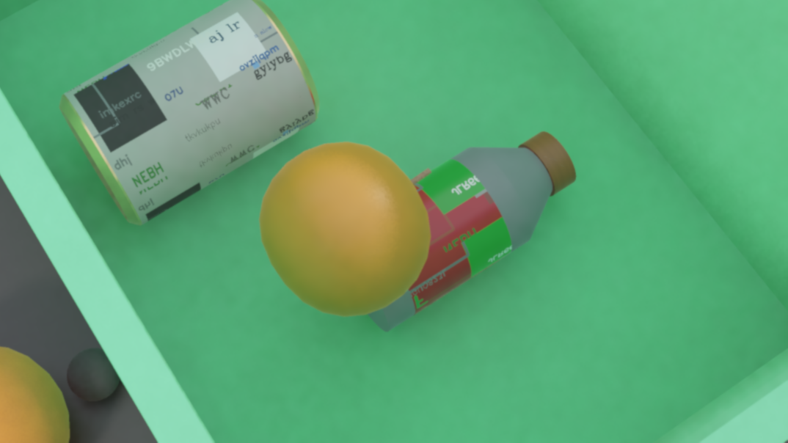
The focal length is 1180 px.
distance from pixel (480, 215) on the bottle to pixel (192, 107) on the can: 14.3 cm.
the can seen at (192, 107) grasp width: 7.2 cm.
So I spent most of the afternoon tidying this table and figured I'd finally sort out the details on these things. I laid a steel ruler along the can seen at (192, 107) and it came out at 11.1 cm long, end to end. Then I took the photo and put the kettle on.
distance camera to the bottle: 55 cm.
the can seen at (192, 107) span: 11.1 cm.
